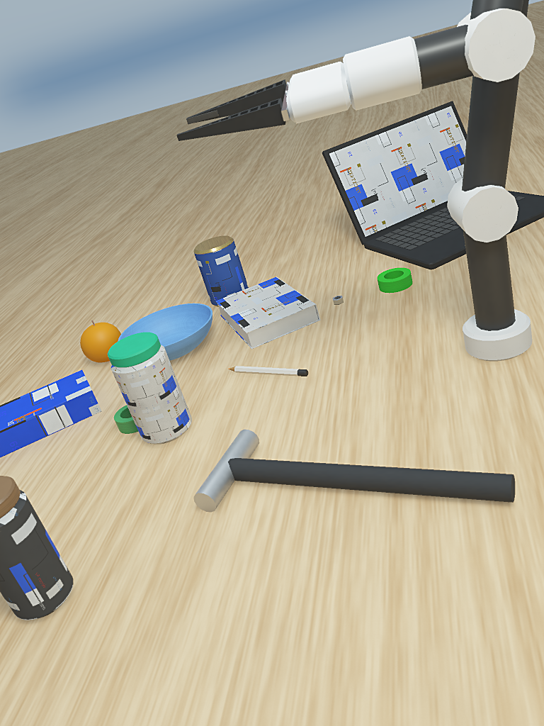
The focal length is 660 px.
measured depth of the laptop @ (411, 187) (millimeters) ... 1287
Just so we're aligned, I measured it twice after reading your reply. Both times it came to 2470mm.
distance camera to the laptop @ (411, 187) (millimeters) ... 2470
